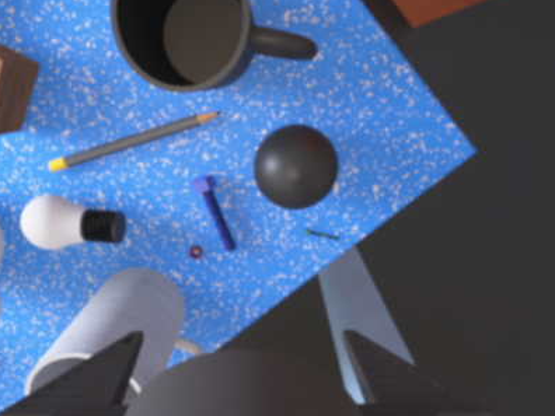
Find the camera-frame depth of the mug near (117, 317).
0.249 metres
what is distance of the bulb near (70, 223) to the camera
0.271 metres
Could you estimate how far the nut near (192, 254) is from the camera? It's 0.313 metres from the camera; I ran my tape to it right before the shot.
0.313 metres
